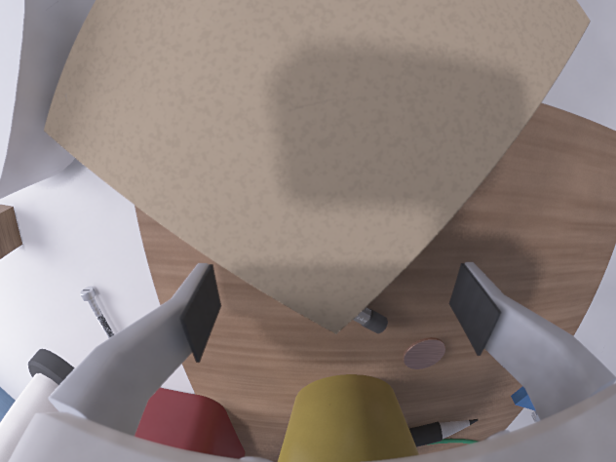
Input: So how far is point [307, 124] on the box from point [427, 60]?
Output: 0.035 metres
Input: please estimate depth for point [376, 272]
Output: 0.083 metres
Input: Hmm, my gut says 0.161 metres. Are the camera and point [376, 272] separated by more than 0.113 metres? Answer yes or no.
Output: No
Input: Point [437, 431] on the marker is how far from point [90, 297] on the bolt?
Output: 0.247 metres
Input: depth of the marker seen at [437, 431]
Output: 0.163 metres
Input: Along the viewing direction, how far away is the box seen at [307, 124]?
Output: 0.067 metres
